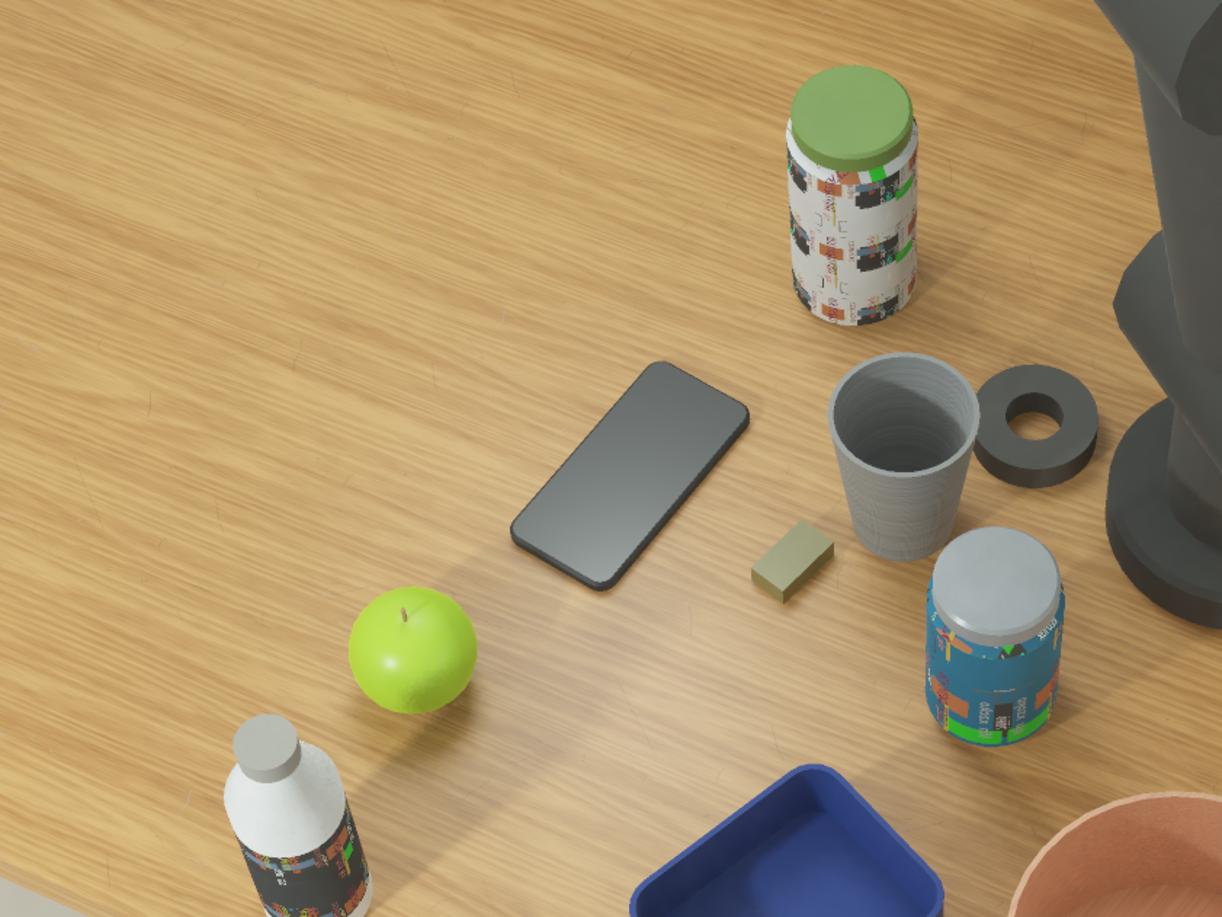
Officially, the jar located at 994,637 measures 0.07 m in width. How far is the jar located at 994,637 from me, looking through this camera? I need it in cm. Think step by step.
True size ~ 7.0 cm (your figure)
Opposite edges: (925, 633), (1060, 639)
Size in pixels = sqrt((1060 - 925)**2 + (639 - 633)**2) = 135 px
Focal length ~ 3120 px
Distance = focal length * true size / size in pixels = 3120 * 7.0 / 135 = 161.8 cm
